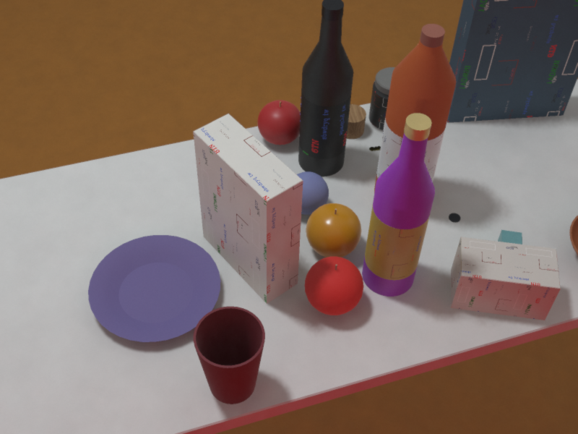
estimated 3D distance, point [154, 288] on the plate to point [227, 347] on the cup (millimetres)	166
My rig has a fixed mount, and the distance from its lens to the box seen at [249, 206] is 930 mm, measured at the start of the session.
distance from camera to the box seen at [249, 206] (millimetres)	930
